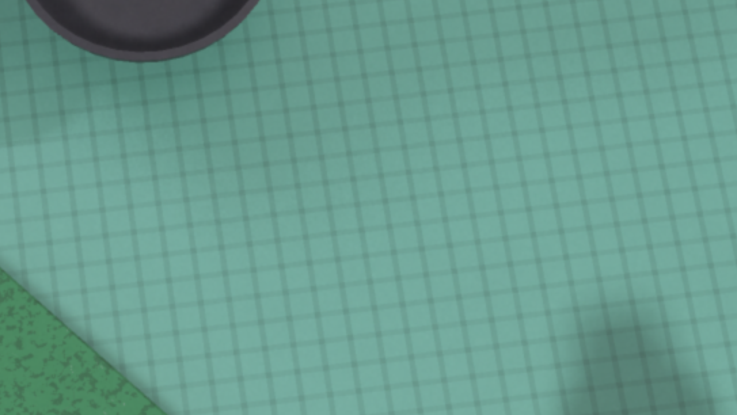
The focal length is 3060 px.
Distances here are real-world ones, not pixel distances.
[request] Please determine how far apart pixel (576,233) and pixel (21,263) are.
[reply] Around 18 centimeters.
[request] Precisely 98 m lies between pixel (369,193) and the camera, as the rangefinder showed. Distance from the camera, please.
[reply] 98 m can't be right. It looks like about 98 centimeters.
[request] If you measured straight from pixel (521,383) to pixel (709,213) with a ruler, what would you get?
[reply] Around 8 centimeters.
